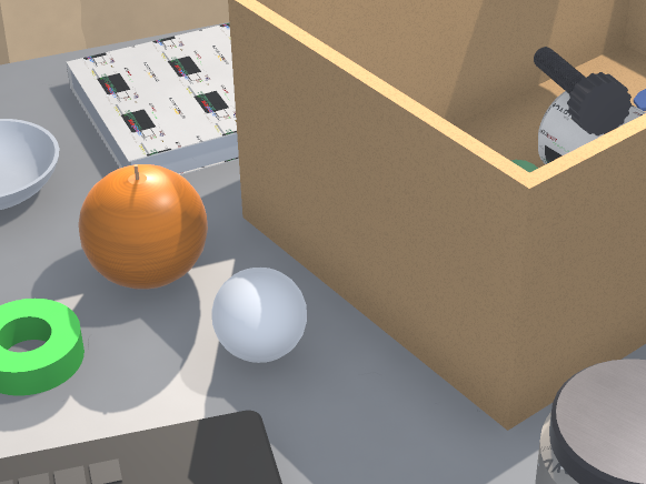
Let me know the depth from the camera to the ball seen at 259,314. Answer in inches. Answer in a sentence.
It's about 31.5 inches away.
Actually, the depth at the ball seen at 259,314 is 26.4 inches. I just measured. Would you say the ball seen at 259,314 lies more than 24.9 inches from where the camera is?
yes
